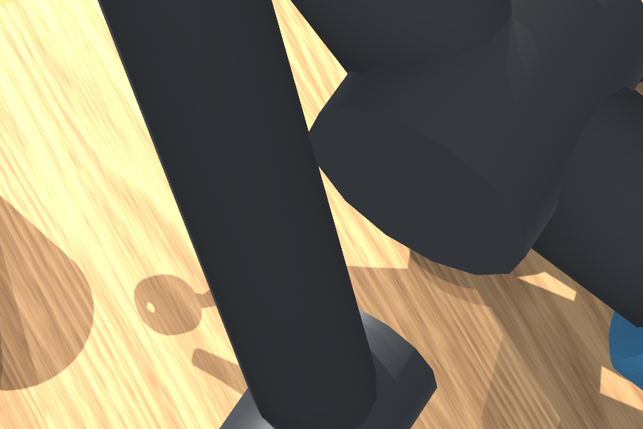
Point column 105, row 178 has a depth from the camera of 108.2 cm.
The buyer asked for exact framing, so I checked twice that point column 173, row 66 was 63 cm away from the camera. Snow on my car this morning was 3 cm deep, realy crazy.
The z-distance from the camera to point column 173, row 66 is 63 cm.
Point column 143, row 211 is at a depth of 106.7 cm.
